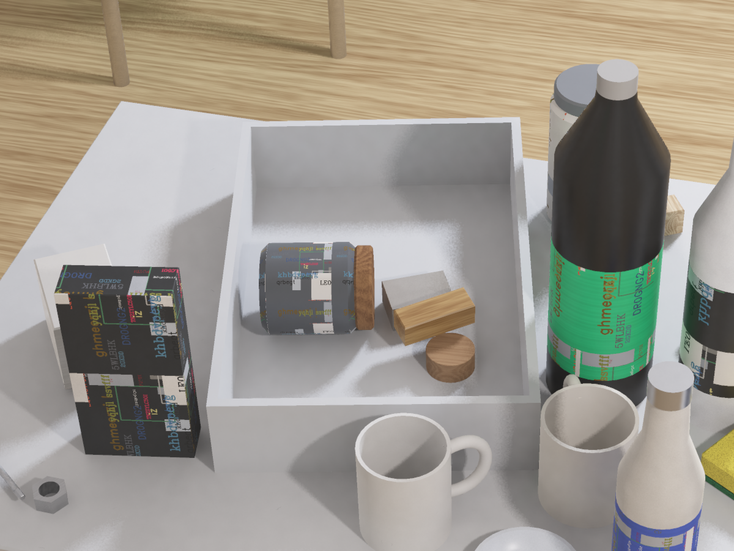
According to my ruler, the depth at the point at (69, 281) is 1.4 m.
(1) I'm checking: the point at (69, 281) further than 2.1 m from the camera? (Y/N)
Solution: N
